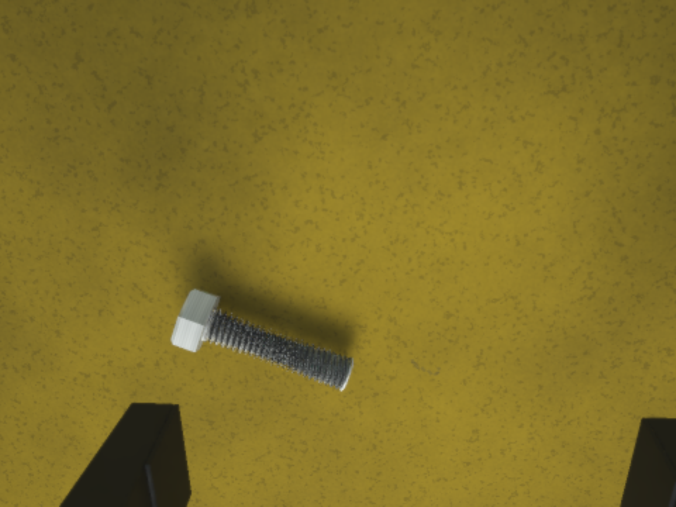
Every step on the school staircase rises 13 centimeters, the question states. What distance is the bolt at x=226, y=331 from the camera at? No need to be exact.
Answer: The depth is 14 centimeters.
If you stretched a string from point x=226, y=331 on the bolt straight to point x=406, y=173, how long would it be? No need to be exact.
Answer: About 5 centimeters.
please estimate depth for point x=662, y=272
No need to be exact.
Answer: Point x=662, y=272 sits about 13 centimeters away.
